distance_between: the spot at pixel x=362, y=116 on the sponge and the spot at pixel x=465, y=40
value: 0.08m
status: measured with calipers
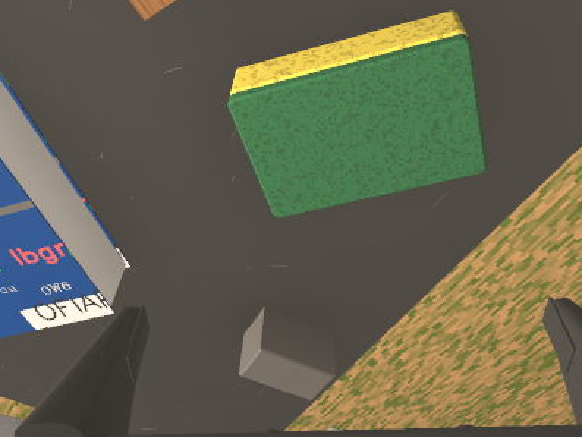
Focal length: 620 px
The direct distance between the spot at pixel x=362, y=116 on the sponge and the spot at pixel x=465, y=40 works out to 0.08m.
